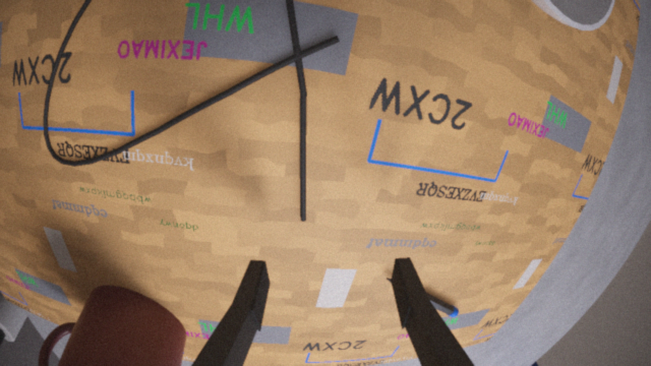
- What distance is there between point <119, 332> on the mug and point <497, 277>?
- 0.298 m
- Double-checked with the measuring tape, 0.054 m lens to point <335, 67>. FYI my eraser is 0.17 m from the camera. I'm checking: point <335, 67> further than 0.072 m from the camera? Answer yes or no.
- no
